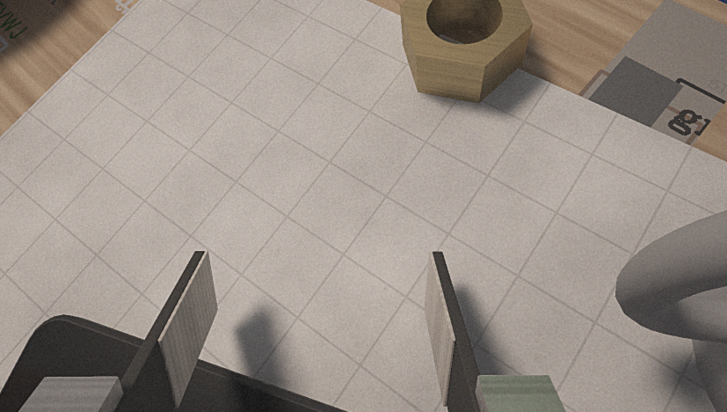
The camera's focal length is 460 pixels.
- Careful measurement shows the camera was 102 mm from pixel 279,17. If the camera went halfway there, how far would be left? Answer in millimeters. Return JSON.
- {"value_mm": 51}
